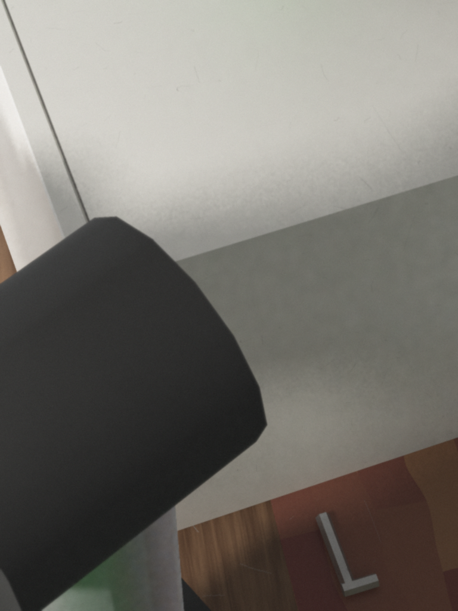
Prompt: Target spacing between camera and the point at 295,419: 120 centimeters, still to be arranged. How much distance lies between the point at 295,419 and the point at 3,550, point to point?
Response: 44.3 centimeters

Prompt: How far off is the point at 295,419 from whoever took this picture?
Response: 103 centimeters

